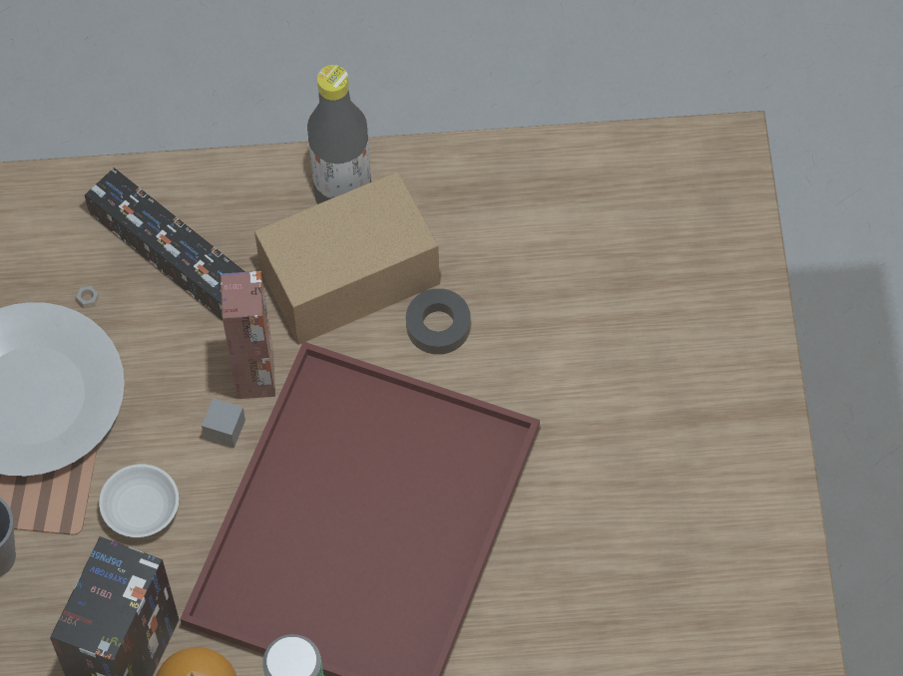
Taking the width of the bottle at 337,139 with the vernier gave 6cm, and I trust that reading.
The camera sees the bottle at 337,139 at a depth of 292cm.
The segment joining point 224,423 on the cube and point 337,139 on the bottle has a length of 32cm.
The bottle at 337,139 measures 6cm across.
